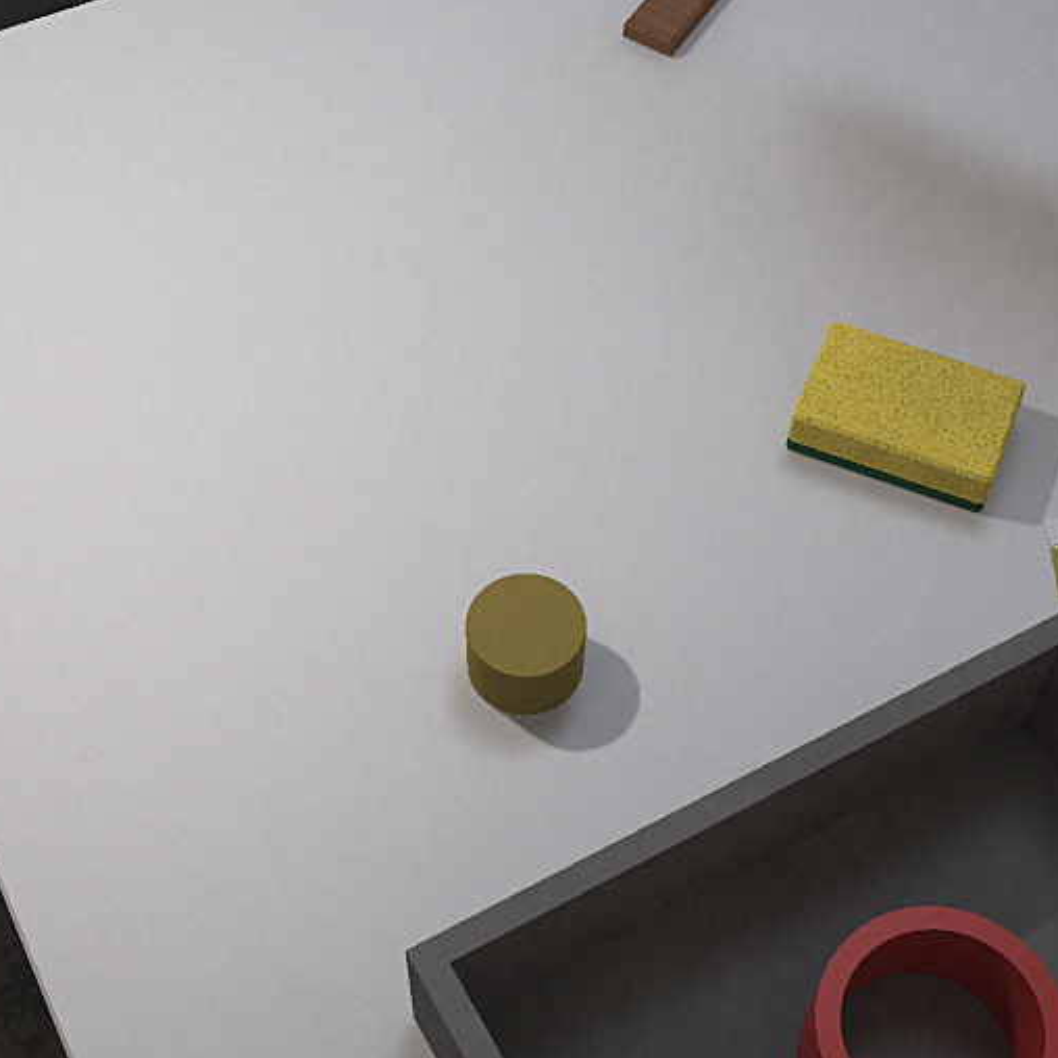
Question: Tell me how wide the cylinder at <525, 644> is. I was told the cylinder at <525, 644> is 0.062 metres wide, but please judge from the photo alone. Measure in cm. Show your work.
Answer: Depth ≈ 79.2 cm
Endpoints: (467, 643), (584, 643)
Size in pixels = 584 - 467 = 117 px
Focal length ≈ 1890 px
Physical size = depth * size in pixels / focal length = 79.2 * 117 / 1890 = 4.9 cm
